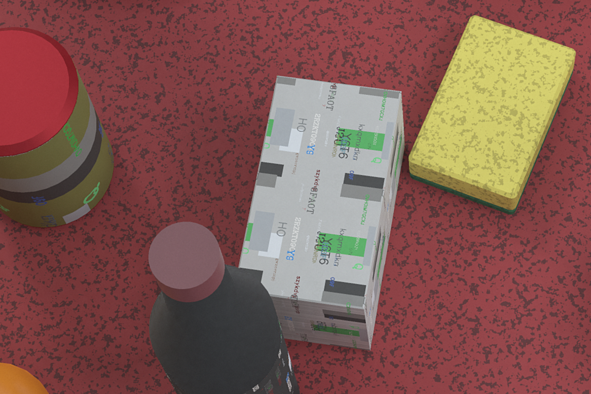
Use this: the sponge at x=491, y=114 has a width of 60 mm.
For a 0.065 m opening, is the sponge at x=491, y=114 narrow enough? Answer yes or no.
yes
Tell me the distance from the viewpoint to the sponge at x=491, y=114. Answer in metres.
0.876 m
